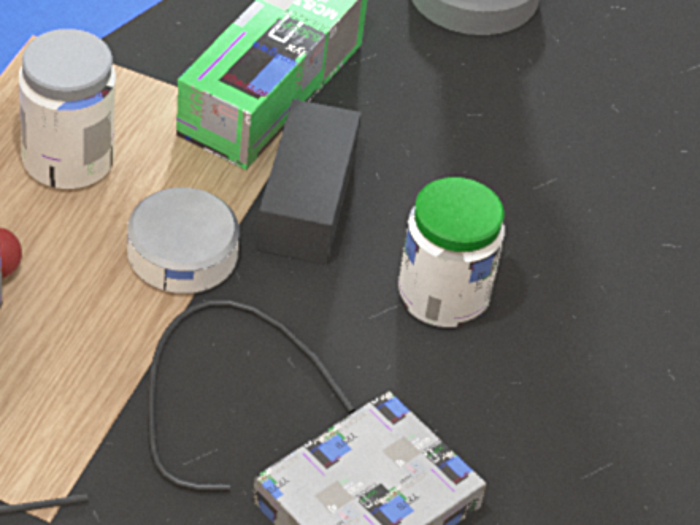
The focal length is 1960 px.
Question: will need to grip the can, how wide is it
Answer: 0.08 metres.

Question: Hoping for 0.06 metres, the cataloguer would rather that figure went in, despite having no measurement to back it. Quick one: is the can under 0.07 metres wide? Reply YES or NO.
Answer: NO.

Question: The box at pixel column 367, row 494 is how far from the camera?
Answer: 1.32 metres.

